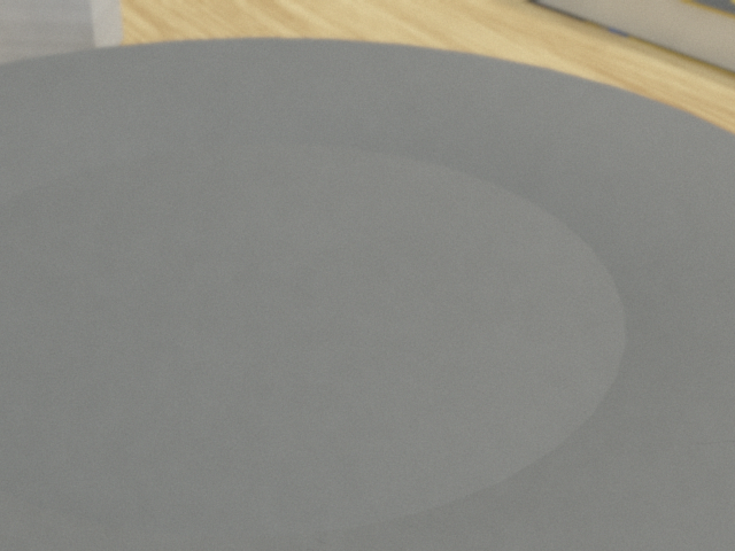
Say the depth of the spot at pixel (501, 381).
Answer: Approximately 21.1 cm
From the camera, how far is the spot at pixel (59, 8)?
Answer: Approximately 34.4 cm
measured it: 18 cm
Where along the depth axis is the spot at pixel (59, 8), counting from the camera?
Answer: 18 cm
